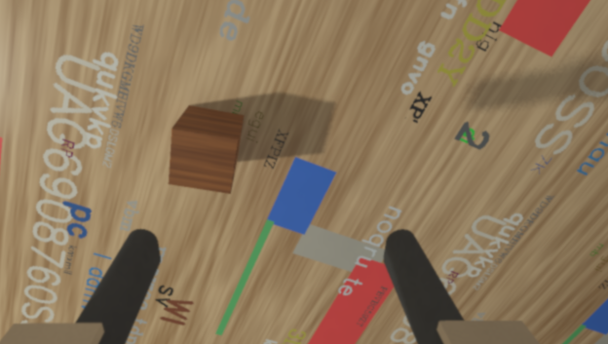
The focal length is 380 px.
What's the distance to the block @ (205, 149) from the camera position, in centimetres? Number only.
20.4
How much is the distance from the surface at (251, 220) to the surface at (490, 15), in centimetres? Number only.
19.8
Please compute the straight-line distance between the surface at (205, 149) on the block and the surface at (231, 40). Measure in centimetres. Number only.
7
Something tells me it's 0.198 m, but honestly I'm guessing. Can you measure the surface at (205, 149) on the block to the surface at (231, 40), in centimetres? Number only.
7
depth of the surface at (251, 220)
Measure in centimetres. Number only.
27.9
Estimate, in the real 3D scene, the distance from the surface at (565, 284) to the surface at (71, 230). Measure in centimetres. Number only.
39.5
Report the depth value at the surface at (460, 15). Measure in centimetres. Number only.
23.4
